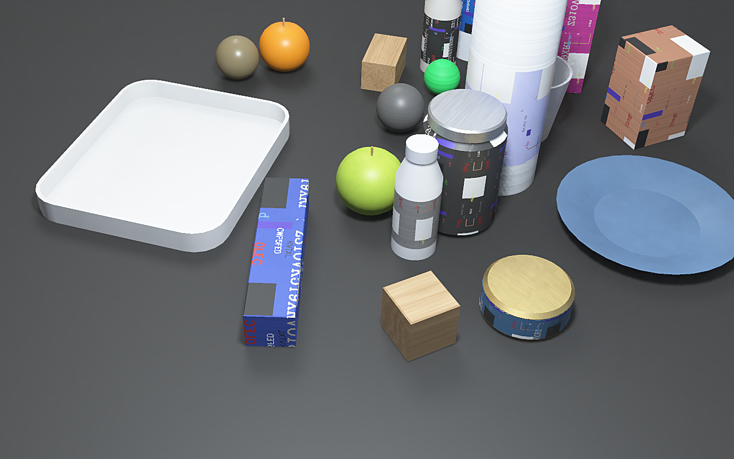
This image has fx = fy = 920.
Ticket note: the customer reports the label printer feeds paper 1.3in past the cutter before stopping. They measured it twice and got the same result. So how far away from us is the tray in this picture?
39.9in.
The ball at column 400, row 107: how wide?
2.2in.
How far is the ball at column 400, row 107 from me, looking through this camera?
41in.
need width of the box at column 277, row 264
1.9in.
